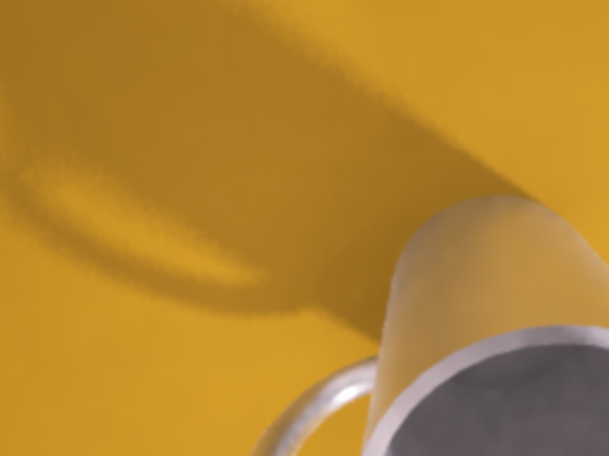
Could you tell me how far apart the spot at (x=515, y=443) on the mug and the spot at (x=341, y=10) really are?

Looks like 0.129 m.

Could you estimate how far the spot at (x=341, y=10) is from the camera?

Estimated at 0.205 m.

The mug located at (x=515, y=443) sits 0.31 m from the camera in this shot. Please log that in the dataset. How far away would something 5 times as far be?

That would be 1.55 m.

